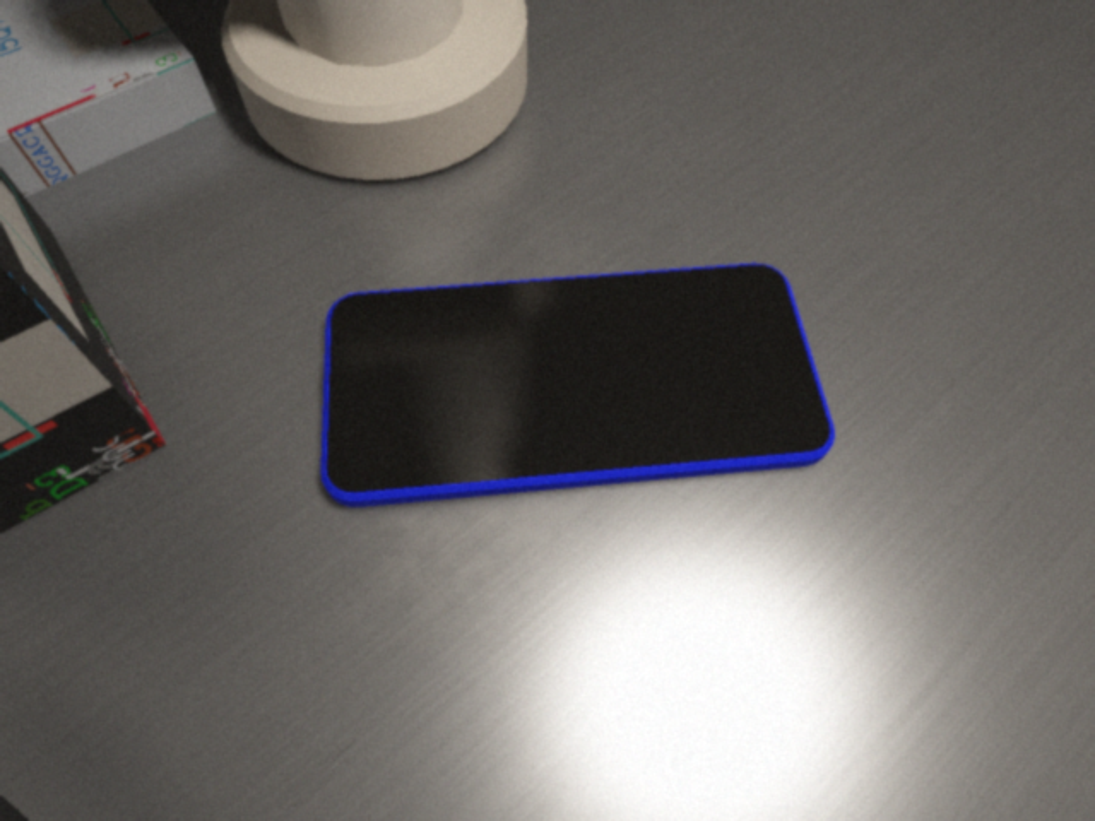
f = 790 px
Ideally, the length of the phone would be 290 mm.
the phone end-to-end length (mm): 159
